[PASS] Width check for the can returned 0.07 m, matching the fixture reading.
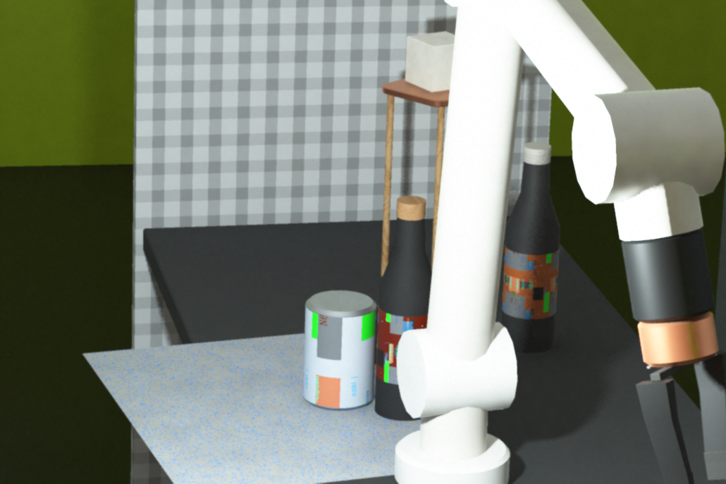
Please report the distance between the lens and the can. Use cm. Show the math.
True span = 7.0 cm (as stated)
Edges: (304, 349), (374, 351)
Span in the image = √((374 - 304)² + (351 - 349)²) = 70 px
Focal length ≈ 2880 px
Depth = focal length × true span / span in the image = 2880 × 7.0 / 70 = 288.0 cm
